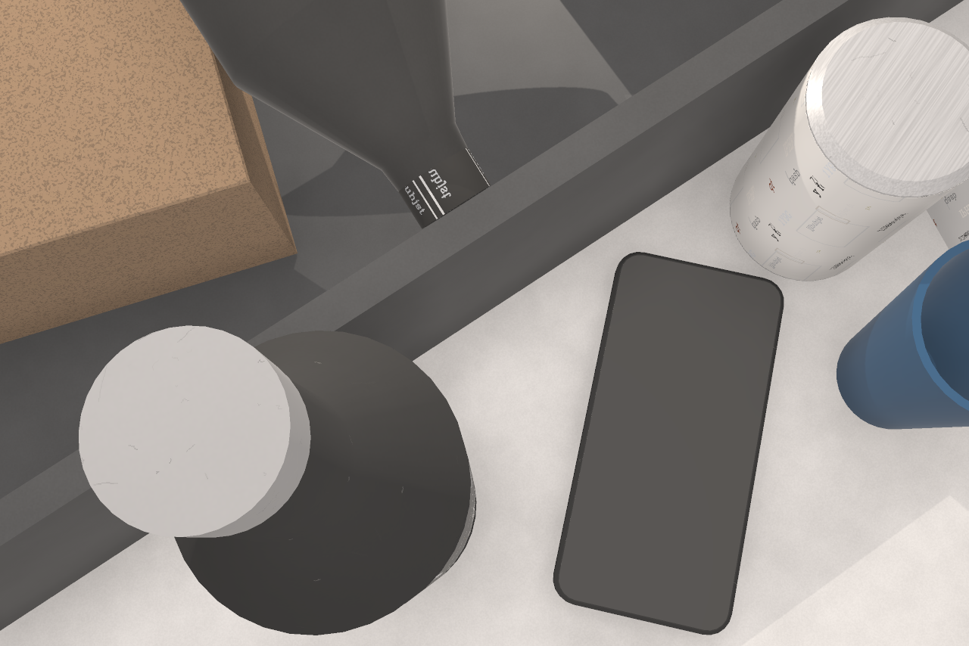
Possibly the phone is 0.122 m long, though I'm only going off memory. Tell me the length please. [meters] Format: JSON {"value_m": 0.154}
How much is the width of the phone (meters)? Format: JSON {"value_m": 0.075}
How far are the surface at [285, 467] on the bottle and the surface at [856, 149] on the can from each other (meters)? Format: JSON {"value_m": 0.262}
